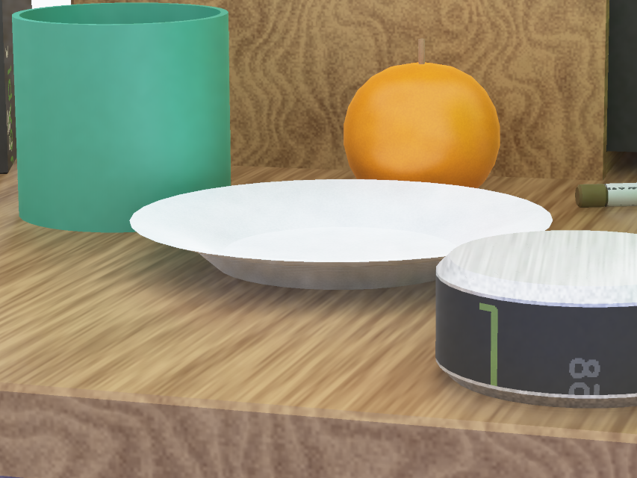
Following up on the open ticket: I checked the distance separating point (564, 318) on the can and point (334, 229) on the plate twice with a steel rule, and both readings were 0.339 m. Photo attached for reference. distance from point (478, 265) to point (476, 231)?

0.251 m

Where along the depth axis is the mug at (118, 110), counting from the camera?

1.172 m

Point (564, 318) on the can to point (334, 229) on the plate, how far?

0.339 m

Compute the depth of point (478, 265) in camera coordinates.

0.875 m

